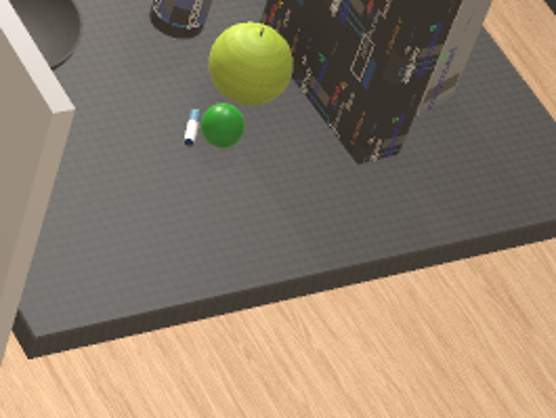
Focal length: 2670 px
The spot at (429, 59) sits 2.53 m from the camera.
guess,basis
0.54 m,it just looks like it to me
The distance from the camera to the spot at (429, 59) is 2.53 m.
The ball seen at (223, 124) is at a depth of 2.53 m.
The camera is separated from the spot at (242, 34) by 2.58 m.
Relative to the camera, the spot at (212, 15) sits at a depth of 2.7 m.
